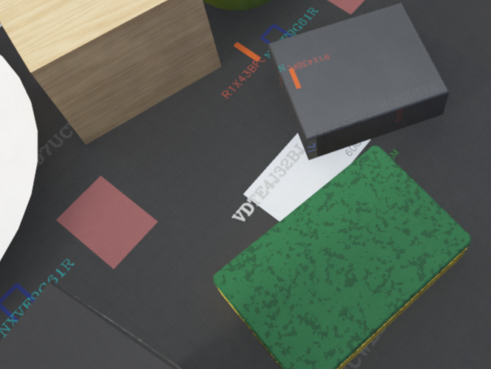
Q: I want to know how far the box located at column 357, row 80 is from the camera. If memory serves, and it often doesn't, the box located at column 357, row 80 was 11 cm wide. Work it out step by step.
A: Physical size: about 8.8 cm
Edge pixels: (286, 102), (428, 54)
Apparent size = sqrt((428 - 286)^2 + (102 - 54)^2) = 150 px
Focal length: about 660 px
Distance from the camera = focal length * physical size / apparent size = 660 * 8.8 / 150 = 38.7 cm
